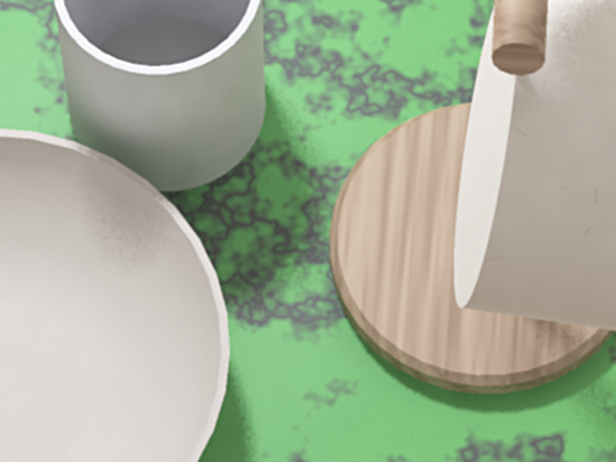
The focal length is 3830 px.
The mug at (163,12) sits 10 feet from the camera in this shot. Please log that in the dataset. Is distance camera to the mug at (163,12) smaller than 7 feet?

no

